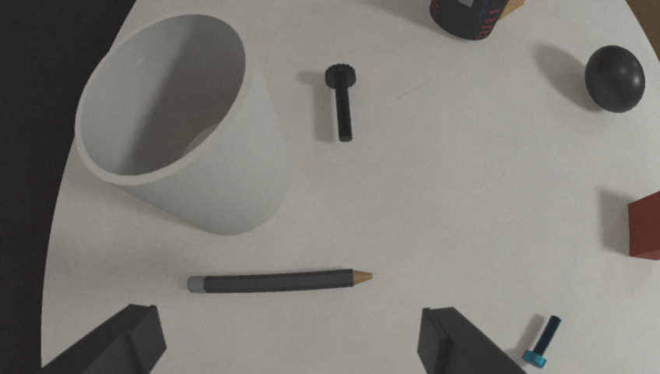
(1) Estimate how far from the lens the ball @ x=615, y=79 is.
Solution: 15.5cm.
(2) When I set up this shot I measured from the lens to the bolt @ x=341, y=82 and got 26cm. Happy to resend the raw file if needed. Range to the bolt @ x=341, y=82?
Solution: 26cm.
